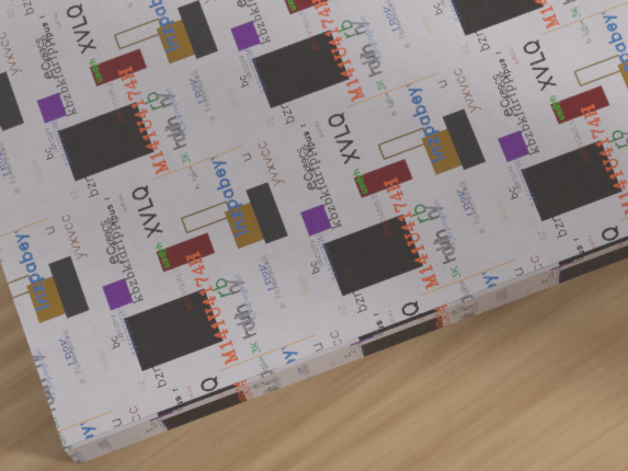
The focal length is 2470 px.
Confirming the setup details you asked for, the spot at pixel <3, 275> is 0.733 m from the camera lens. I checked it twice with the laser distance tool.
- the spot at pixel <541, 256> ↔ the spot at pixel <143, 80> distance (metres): 0.128
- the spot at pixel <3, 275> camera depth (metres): 0.733
